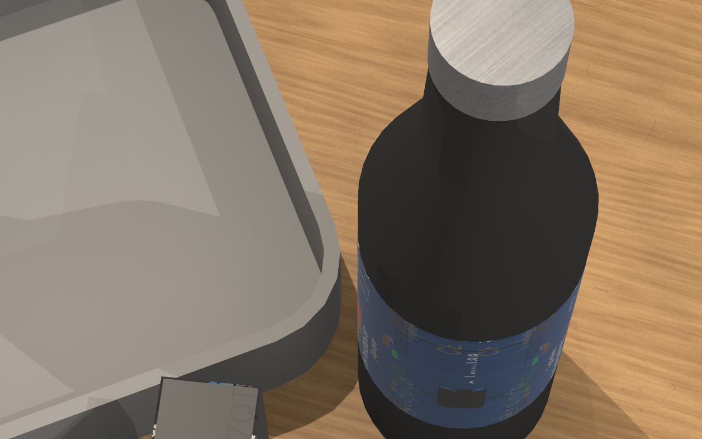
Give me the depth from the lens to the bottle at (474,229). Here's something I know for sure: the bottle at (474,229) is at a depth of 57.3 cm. 57.3 cm
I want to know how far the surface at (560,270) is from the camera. About 59.8 cm
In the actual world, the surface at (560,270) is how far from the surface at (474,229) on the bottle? About 3.8 cm
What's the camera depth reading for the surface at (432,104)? About 53.8 cm
